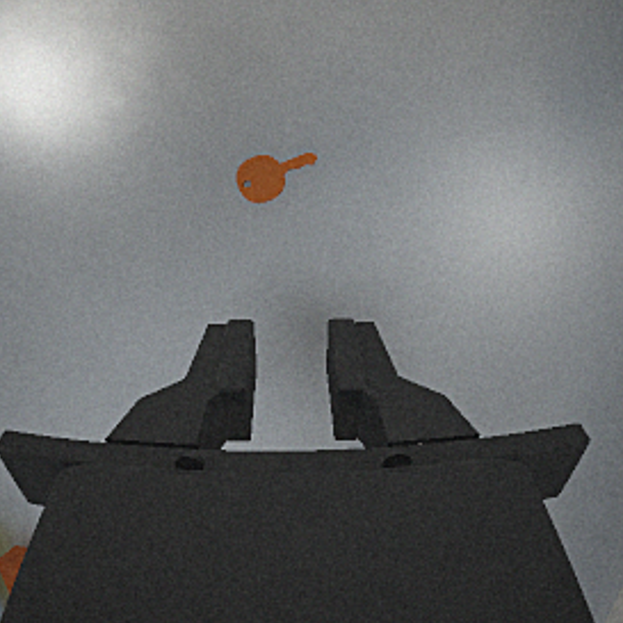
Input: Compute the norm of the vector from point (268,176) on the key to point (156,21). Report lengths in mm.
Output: 121 mm
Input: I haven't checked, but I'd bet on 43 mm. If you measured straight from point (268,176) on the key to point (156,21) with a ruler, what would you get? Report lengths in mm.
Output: 121 mm
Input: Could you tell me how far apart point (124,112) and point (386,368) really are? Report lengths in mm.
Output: 205 mm
